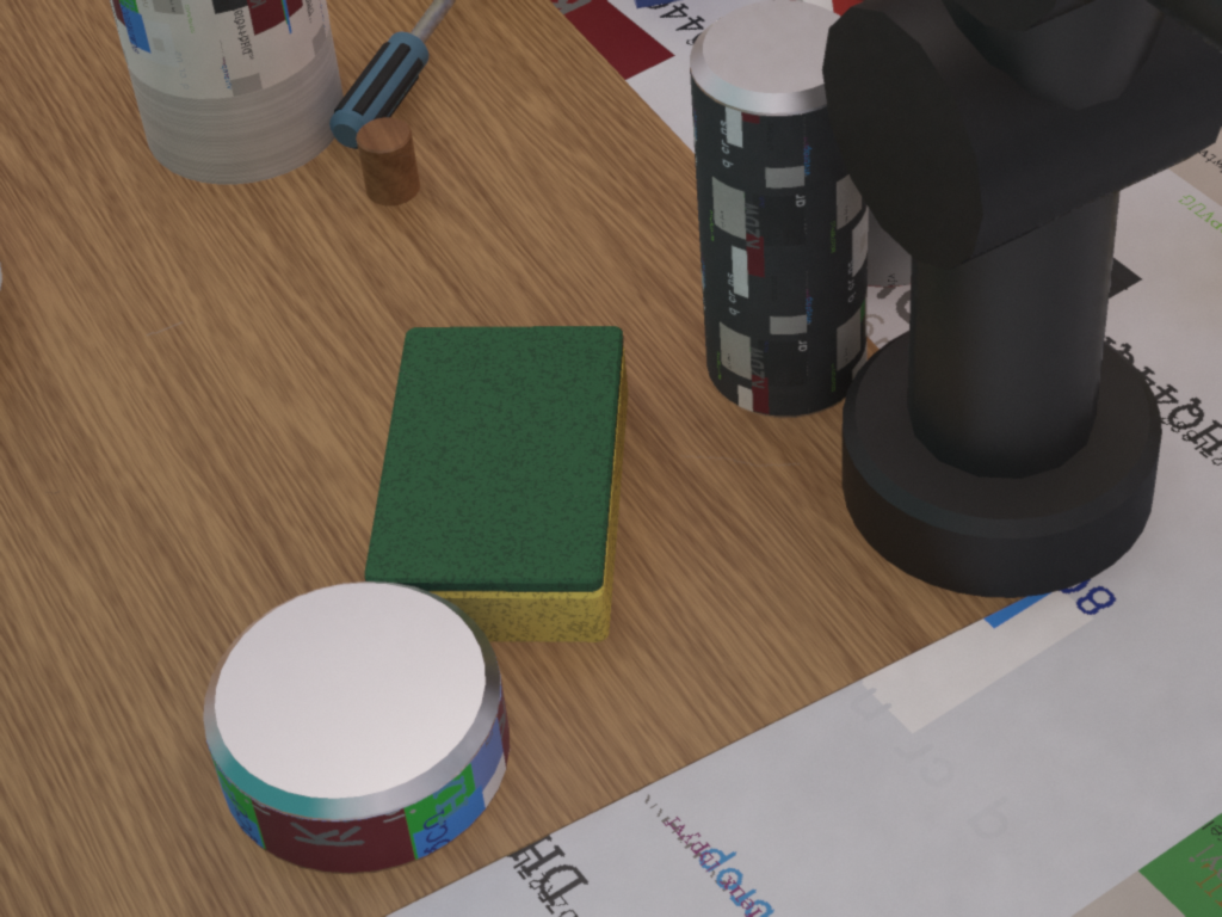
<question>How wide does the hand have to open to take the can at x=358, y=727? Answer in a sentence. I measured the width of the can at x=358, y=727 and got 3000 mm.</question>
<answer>It looks closer to 83 mm, so I'd double-check that 3000 mm.</answer>
